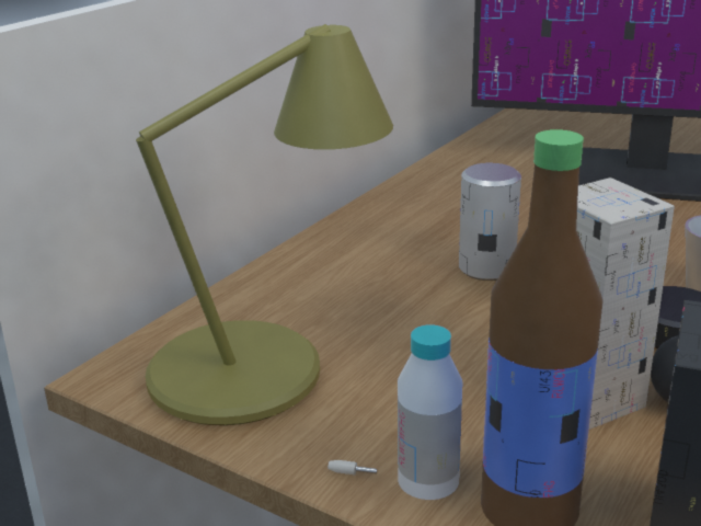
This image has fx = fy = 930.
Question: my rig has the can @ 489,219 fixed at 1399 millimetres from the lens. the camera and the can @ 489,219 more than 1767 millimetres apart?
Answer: nope

